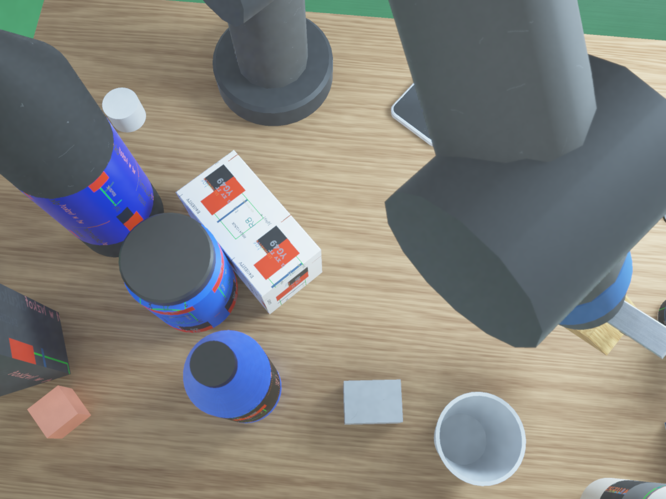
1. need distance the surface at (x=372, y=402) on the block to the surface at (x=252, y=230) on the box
About 0.185 m
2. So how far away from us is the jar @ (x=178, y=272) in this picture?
About 0.492 m
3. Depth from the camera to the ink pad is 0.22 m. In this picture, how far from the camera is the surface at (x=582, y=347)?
About 0.597 m
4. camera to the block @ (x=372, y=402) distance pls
About 0.548 m
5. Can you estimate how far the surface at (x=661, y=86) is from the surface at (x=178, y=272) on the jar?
About 0.557 m
